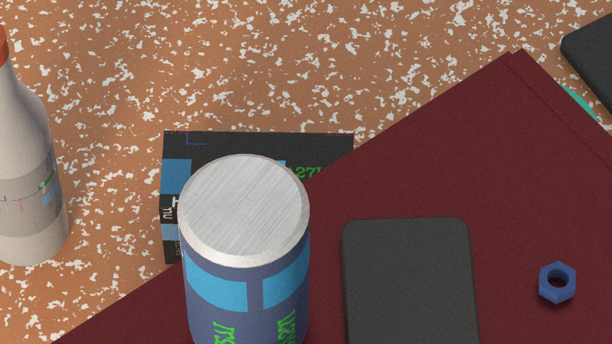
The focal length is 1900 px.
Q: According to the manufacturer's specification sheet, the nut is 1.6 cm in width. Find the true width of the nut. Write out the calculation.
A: Actual size ≈ 1.6 cm (given)
No estimate is needed, so the answer is 1.6 cm.
